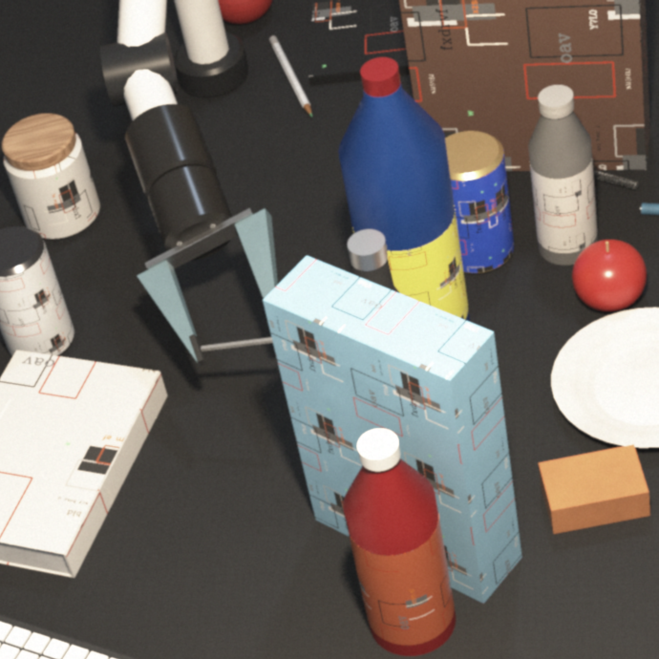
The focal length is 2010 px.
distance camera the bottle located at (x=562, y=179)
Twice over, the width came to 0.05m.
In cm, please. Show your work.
Physical span = 5.0 cm (as stated)
Opposite edges: (531, 177), (592, 172)
Span in pixels = √((592 − 531)² + (177 − 172)²) = 61 px
Distance from the camera = focal length × physical span / span in pixels = 2010 × 5.0 / 61 = 164.8 cm
